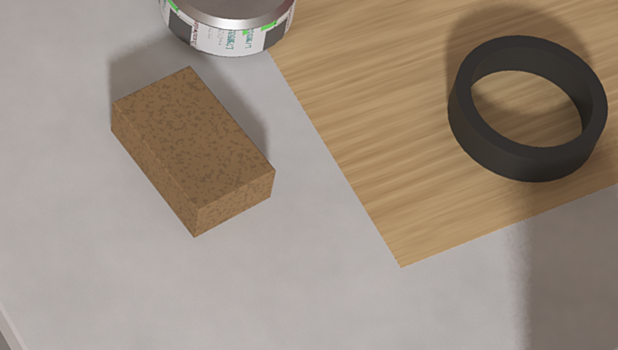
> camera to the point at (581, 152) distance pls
93.5 cm.
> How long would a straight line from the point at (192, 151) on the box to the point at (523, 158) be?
I get 19.7 cm.
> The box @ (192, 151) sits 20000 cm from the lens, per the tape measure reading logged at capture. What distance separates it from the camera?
That 20000 cm doesn't fit this picture. I'd estimate 89 cm.
